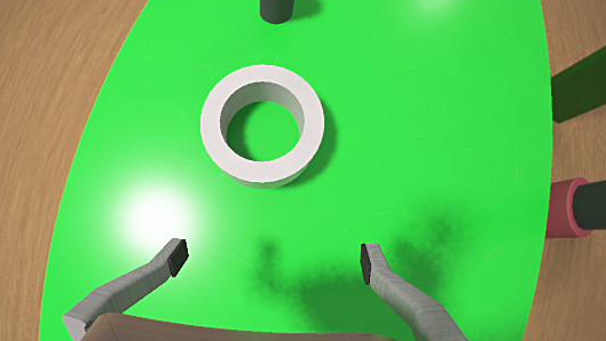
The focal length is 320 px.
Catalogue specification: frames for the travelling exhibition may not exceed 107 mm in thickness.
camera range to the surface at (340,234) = 318 mm.
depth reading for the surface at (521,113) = 372 mm.
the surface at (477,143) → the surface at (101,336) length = 401 mm.
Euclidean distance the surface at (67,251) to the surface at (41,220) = 1040 mm.
